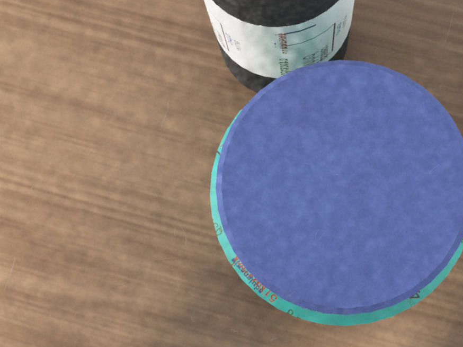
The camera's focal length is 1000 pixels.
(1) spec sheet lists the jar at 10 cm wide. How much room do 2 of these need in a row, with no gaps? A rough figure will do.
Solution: 20 cm
